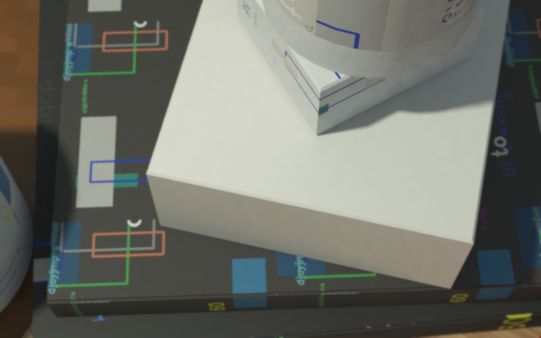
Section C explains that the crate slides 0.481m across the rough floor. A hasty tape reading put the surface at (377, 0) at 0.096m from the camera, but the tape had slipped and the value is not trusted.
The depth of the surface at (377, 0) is 0.249m.
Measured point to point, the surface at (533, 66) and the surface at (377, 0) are 0.143m apart.
